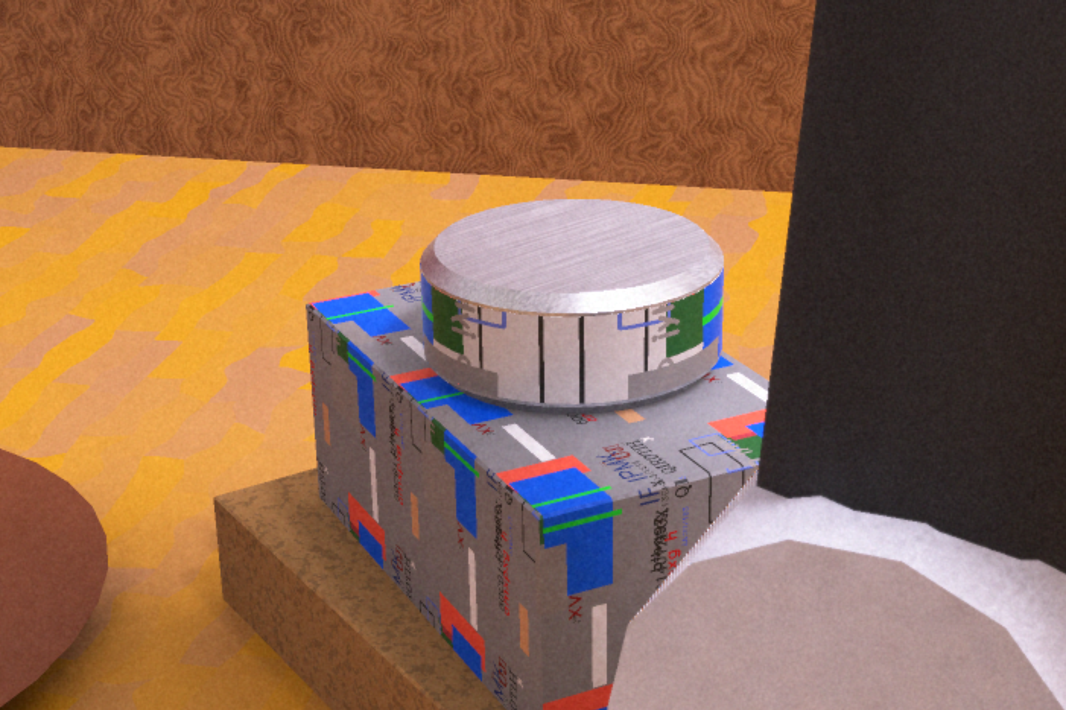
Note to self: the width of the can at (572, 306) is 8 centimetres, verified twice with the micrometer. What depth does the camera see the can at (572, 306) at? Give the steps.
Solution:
Actual size ≈ 8.0 cm (as stated)
Opposite edges: (421, 307), (721, 307)
Size in pixels = 721 - 421 = 300 px
Focal length ≈ 1960 px
Distance from the camera = focal length × actual size / size in pixels = 1960 × 8.0 / 300 = 52.3 cm
